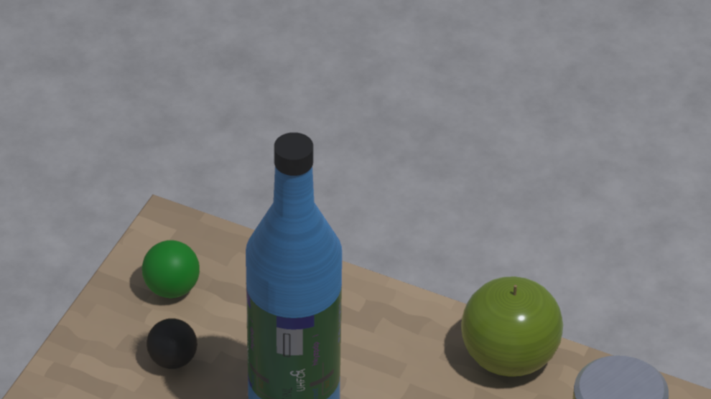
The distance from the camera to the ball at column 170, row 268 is 8 feet.
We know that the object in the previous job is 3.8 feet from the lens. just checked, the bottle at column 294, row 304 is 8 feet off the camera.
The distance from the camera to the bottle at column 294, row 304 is 8 feet.
